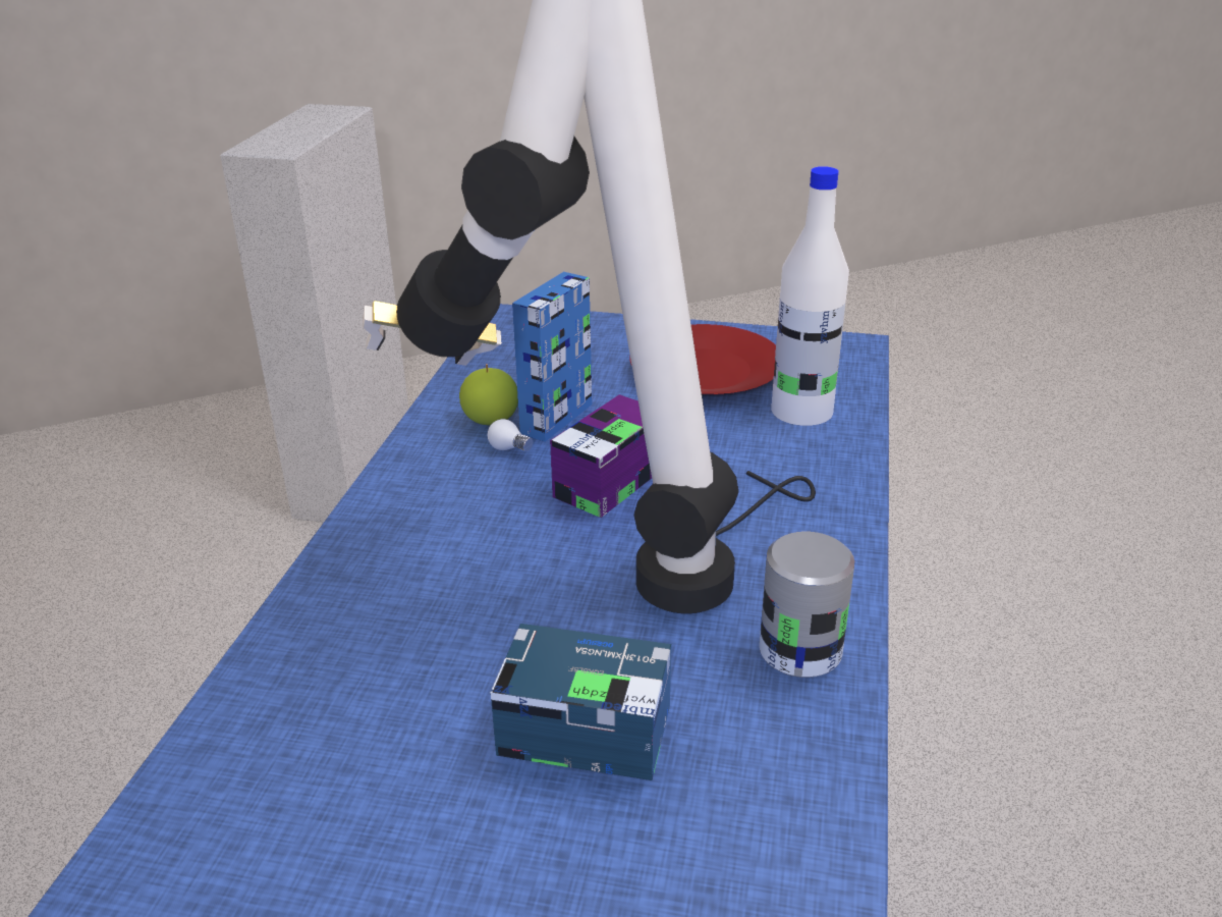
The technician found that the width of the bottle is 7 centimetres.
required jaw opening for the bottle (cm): 7
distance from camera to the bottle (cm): 119
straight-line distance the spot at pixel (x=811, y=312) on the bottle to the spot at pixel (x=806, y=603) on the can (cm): 43
